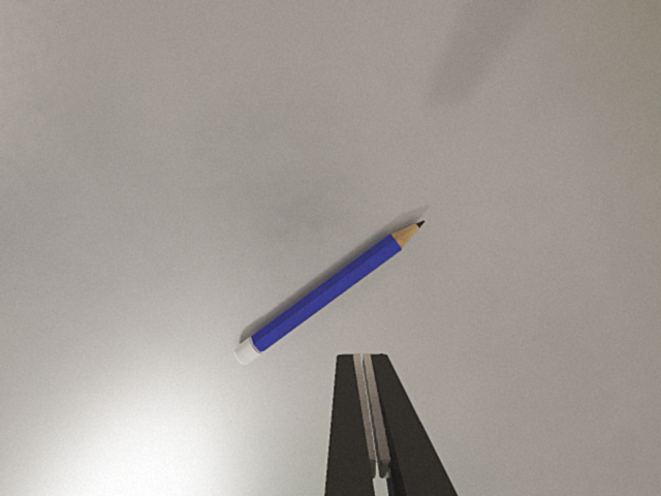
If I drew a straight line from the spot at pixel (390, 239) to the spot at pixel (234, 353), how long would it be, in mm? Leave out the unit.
78
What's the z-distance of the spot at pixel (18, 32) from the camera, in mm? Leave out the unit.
137
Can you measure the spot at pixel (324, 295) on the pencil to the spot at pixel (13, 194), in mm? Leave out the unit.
122
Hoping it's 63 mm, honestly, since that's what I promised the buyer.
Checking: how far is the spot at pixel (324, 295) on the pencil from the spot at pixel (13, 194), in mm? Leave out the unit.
122
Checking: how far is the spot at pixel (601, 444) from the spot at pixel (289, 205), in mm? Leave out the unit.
192
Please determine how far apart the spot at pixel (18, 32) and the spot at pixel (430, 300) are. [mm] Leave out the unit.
182
